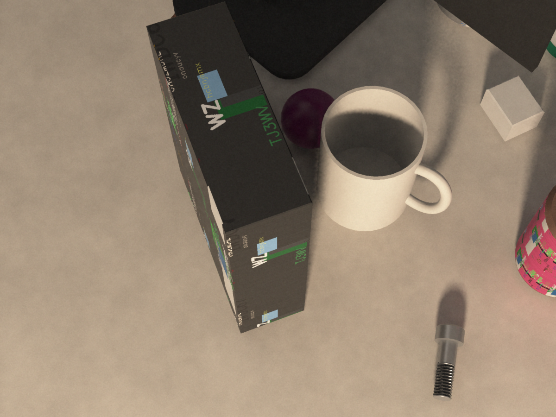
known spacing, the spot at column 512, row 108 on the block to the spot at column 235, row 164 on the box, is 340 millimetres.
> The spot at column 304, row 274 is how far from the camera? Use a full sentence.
Relative to the camera, the spot at column 304, row 274 sits at a depth of 670 millimetres.
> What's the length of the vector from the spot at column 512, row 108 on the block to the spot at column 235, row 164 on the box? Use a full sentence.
The vector from the spot at column 512, row 108 on the block to the spot at column 235, row 164 on the box has a length of 340 millimetres.
